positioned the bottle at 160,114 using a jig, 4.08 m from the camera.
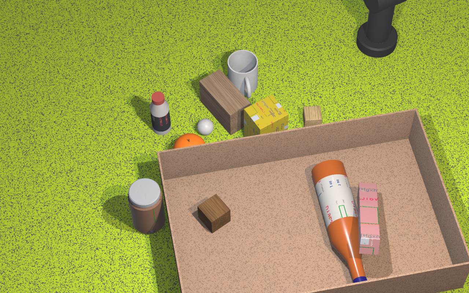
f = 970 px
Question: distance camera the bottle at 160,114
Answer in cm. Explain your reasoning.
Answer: Distance from the camera = 408.0 cm (from the question)
No estimate is needed, so the answer is 408.0 cm.
